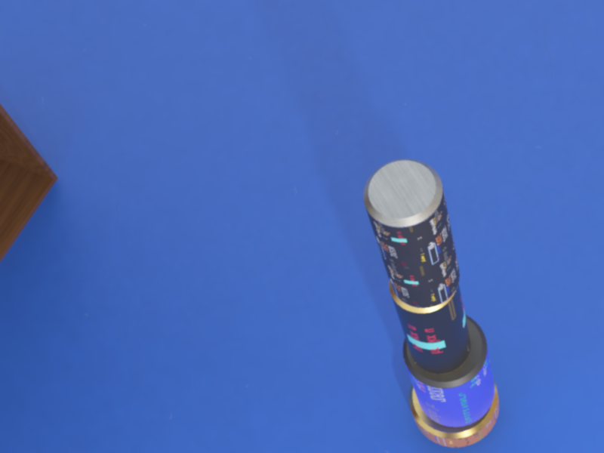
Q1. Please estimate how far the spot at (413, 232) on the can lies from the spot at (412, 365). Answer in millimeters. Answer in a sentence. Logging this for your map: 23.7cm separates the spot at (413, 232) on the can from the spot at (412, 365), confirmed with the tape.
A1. Between the spot at (413, 232) on the can and the spot at (412, 365), the distance is 237 mm.

